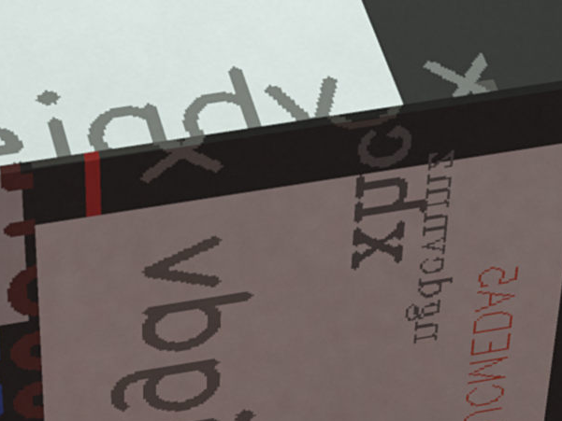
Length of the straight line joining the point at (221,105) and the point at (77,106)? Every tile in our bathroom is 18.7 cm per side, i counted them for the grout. around 1.9 cm
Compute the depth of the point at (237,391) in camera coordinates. around 42.9 cm
